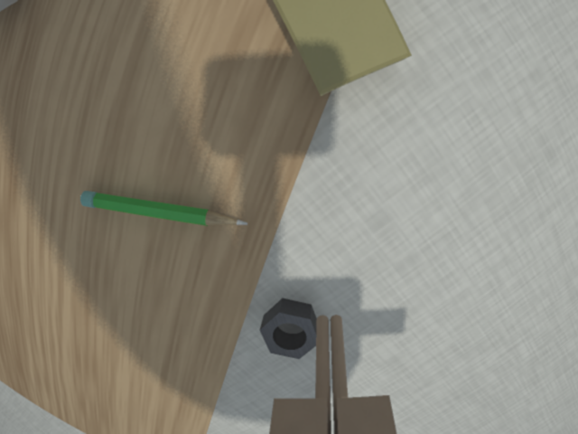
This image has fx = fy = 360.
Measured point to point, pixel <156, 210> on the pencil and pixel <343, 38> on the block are 11 cm apart.
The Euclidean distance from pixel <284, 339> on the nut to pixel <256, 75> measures 13 cm.
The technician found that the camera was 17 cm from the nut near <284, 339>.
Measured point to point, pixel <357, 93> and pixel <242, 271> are 9 cm apart.
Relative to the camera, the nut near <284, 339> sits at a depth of 17 cm.
